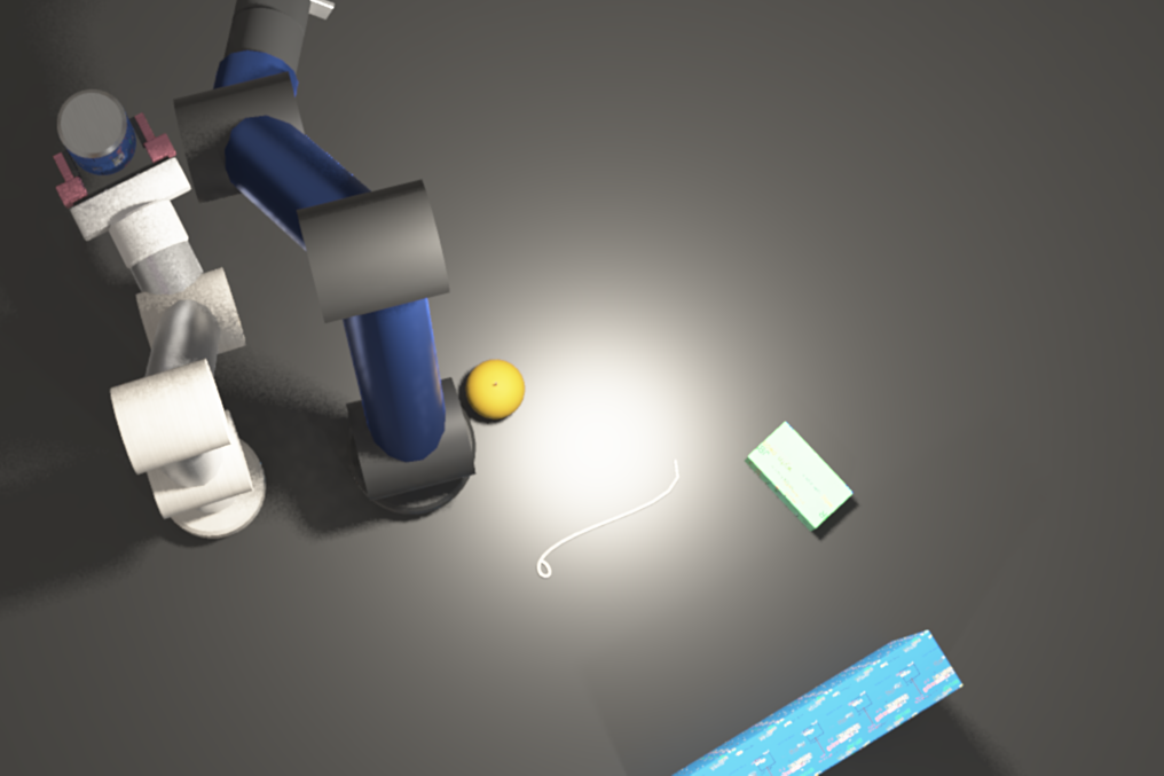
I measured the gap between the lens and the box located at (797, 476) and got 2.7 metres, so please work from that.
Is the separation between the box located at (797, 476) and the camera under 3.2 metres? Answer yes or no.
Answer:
Yes
